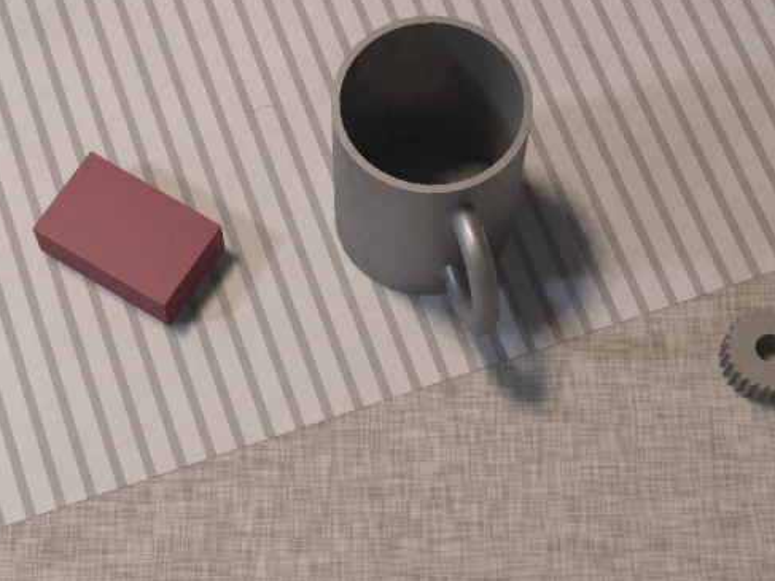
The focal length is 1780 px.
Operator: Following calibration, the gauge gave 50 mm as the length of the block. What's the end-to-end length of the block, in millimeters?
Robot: I'll go with the given 50 mm.
